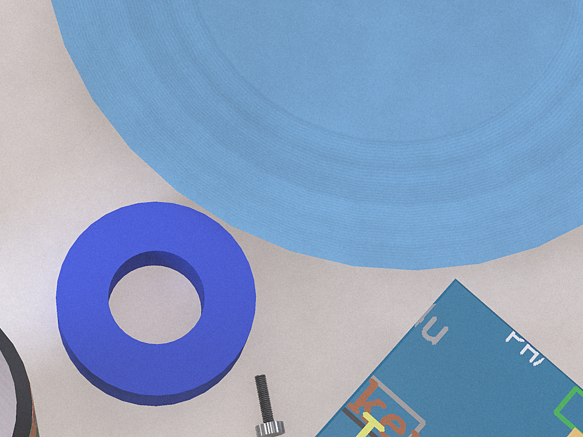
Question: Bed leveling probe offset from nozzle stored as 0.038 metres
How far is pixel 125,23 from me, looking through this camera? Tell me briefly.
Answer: Its depth is about 0.602 metres.

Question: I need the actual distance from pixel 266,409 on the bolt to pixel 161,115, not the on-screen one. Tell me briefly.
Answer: That's roughly 0.107 metres.

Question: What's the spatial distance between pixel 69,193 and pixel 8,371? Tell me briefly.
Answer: Estimated: 0.151 metres.

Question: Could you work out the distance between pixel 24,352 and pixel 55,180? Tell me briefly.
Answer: It's about 0.062 metres.

